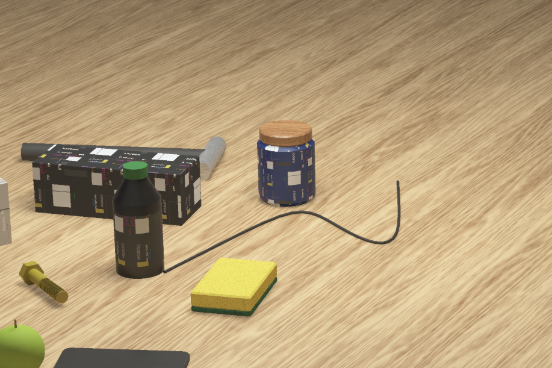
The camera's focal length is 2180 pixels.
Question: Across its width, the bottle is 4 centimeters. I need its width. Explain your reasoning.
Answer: Physical size = 4.0 cm (as stated)
There's nothing to calculate: the width is 4.0 cm.
